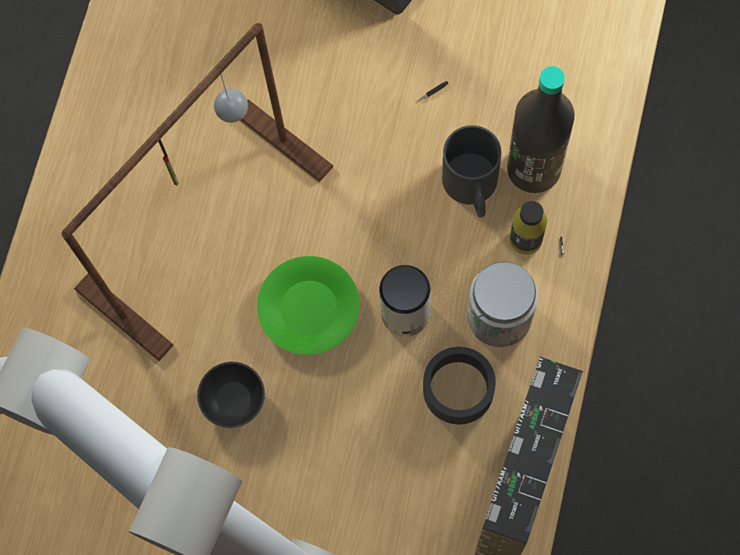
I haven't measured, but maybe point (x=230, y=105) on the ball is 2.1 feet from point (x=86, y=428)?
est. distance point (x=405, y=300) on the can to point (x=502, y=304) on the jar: 0.4 feet
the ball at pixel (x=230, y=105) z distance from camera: 6.1 feet
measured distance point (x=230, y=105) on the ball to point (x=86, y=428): 1.8 feet
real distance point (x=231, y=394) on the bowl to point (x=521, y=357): 1.3 feet
